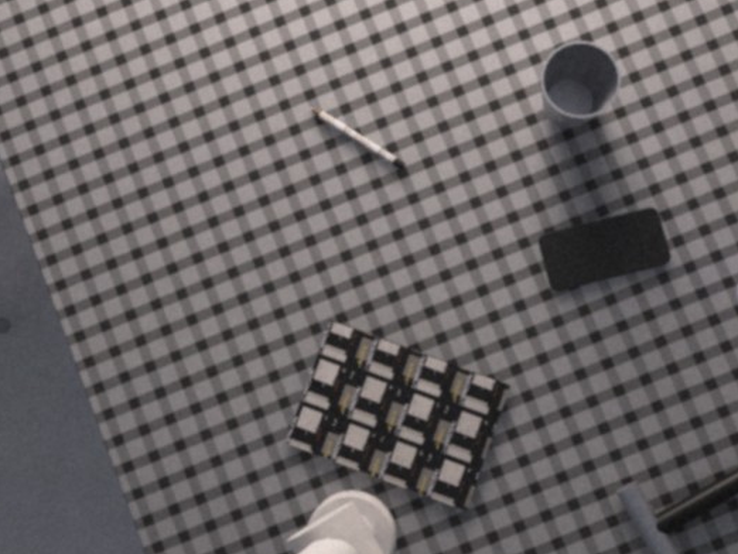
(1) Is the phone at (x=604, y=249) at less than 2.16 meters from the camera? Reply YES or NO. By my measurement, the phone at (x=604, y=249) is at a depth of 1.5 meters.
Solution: YES
